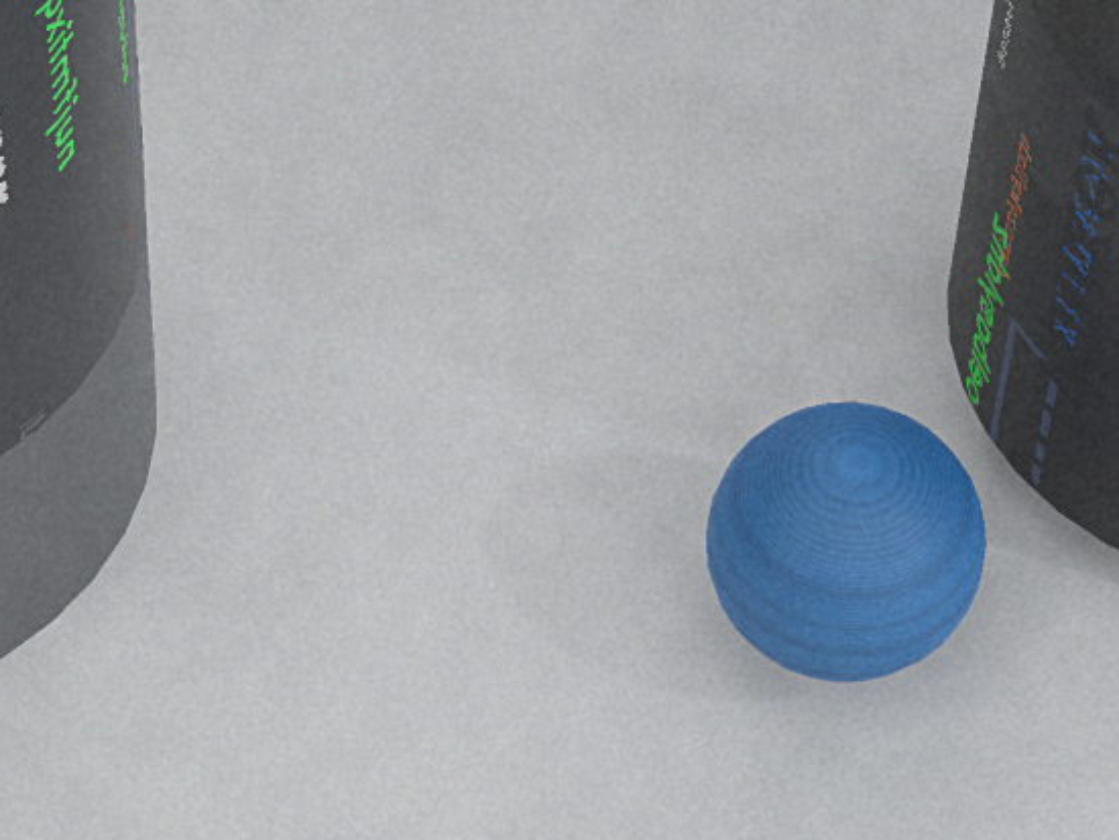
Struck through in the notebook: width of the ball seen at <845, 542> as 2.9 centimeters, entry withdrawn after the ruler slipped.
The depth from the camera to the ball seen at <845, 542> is 57.2 centimeters.
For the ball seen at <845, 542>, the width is 3.3 centimeters.
